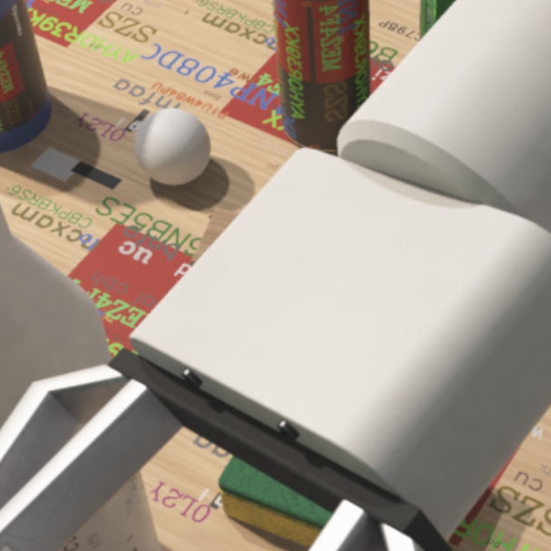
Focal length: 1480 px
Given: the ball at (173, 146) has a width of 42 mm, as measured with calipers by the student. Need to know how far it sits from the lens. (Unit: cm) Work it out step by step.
Real span = 4.2 cm (from the question)
Edge pixels: (134, 146), (210, 146)
Span in the image = 210 − 134 = 76 px
Distance = focal length × real span / span in the image = 1480 × 4.2 / 76 = 81.8 cm
